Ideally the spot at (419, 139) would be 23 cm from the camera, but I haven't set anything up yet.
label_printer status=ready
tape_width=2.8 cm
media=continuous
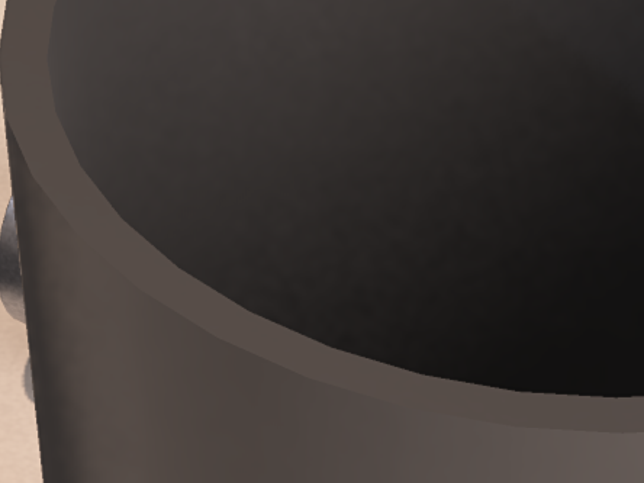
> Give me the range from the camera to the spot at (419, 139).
That's 27.7 cm.
